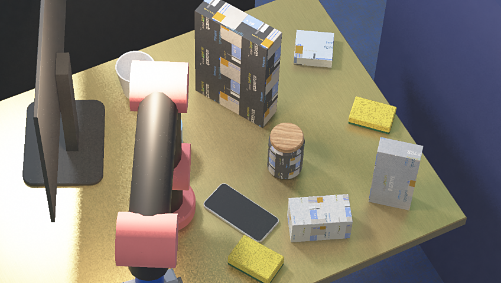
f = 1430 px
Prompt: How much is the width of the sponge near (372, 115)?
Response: Approximately 0.2 feet.

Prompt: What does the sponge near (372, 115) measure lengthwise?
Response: Approximately 0.3 feet.

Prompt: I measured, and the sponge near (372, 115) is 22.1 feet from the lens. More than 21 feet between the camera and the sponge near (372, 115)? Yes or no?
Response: Yes.

